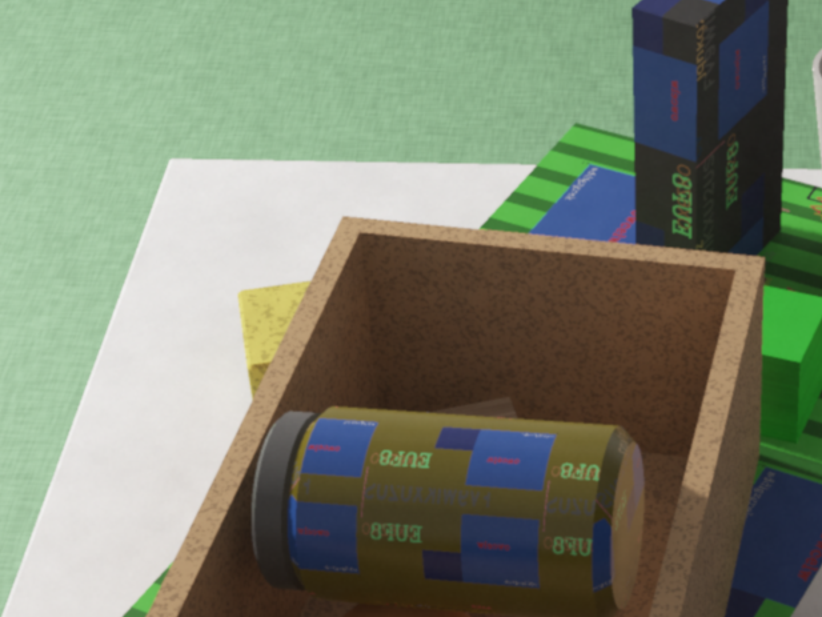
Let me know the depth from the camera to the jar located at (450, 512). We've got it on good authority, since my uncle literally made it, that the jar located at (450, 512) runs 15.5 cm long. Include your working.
True size = 15.5 cm (given)
Edge pixels: (252, 500), (643, 526)
Size in pixels = √((643 − 252)² + (526 − 500)²) = 392 px
Focal length ≈ 2270 px
Depth = focal length × true size / size in pixels = 2270 × 15.5 / 392 = 89.8 cm
